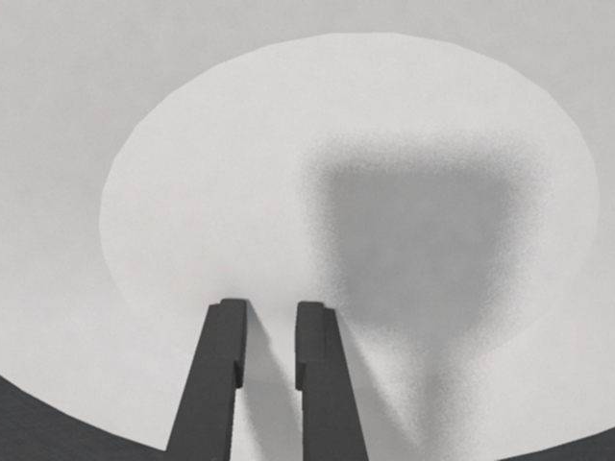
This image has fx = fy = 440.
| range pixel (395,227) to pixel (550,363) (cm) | 6.1 |
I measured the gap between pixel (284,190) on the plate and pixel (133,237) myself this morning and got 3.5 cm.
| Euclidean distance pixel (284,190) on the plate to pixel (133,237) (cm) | 3.5 |
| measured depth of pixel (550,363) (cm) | 11.7 |
